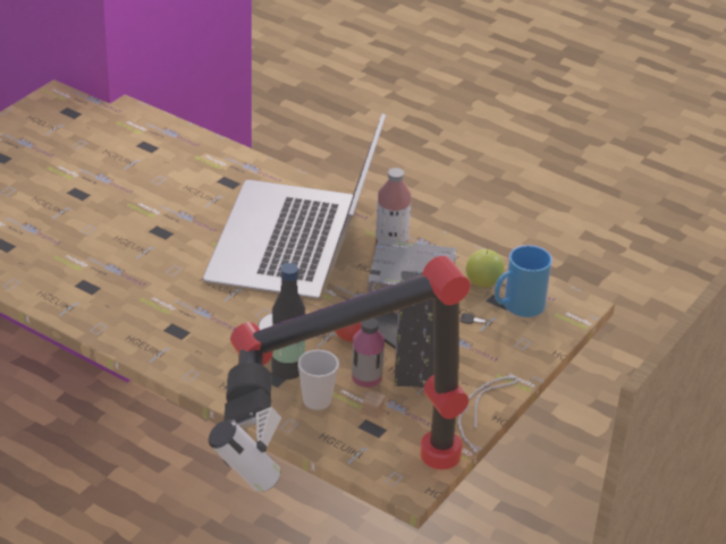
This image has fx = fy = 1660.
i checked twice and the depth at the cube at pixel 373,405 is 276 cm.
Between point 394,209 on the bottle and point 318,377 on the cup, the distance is 47 cm.
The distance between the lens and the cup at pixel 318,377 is 273 cm.
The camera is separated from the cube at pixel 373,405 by 276 cm.
